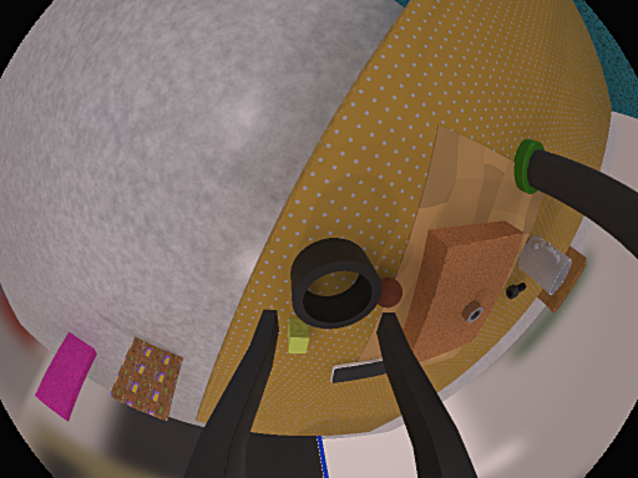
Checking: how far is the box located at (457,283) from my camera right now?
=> roughly 9.9 inches
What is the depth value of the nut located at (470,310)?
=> roughly 10.7 inches
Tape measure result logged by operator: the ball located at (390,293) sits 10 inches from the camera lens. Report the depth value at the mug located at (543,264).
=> roughly 10.5 inches
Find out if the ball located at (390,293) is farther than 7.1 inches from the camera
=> yes
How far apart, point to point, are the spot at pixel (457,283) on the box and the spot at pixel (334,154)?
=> roughly 8.9 inches
